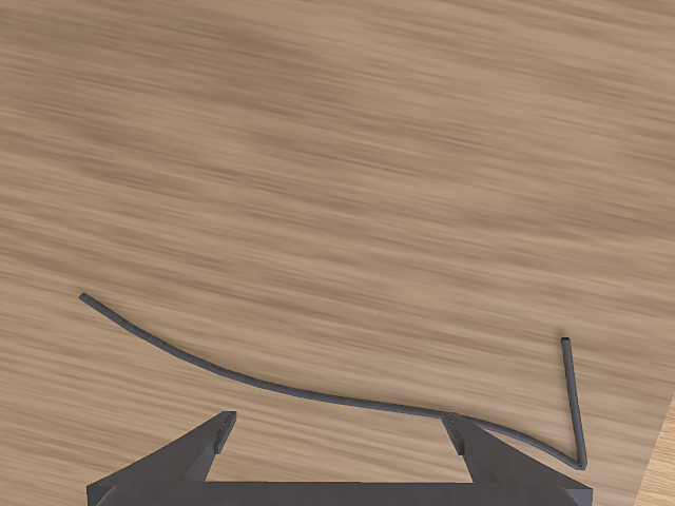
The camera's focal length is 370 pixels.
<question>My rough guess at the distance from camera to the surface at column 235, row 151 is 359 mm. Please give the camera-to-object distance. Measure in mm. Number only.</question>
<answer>236</answer>
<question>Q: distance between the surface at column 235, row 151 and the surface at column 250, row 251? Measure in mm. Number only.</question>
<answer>65</answer>
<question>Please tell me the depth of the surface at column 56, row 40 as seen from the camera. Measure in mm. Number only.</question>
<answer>233</answer>
